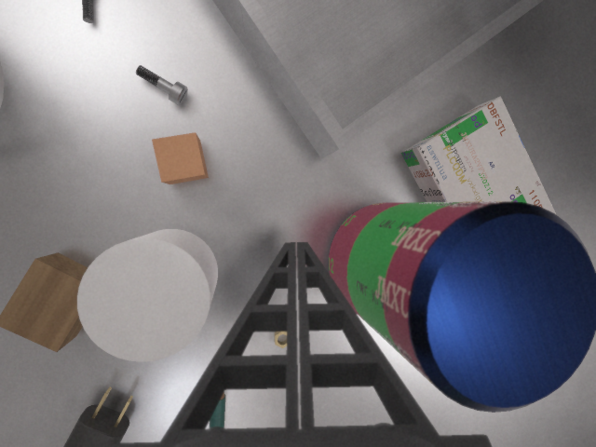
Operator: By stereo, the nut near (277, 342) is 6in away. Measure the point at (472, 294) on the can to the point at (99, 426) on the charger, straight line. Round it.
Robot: Approx. 6in.
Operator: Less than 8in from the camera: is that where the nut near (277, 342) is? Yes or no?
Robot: Yes.
